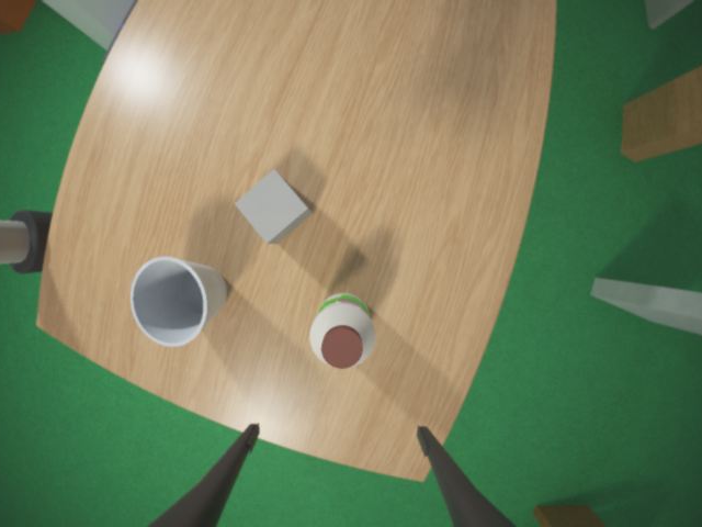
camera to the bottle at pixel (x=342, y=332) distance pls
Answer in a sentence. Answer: The bottle at pixel (x=342, y=332) sits 9.6 in from the camera.
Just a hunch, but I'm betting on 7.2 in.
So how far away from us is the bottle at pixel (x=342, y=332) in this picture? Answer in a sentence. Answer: Seen from the camera, the bottle at pixel (x=342, y=332) lies at a depth of 9.6 in.
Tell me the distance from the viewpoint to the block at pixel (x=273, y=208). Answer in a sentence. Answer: The depth at the block at pixel (x=273, y=208) is 11.8 in.
